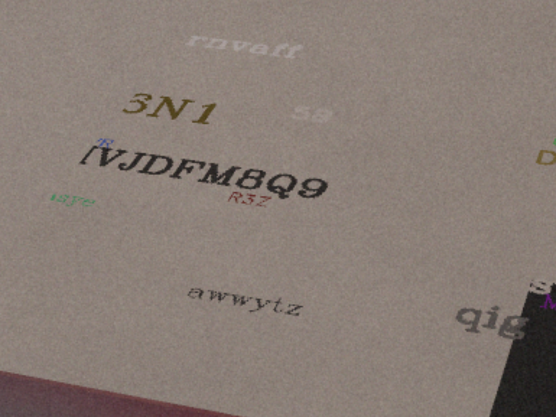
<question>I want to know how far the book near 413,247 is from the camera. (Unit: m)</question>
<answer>0.305m</answer>
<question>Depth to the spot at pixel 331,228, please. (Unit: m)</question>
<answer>0.312m</answer>
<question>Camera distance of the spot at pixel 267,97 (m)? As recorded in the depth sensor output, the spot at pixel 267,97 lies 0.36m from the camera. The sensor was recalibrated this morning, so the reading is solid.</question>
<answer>0.36m</answer>
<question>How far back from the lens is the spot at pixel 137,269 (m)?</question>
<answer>0.303m</answer>
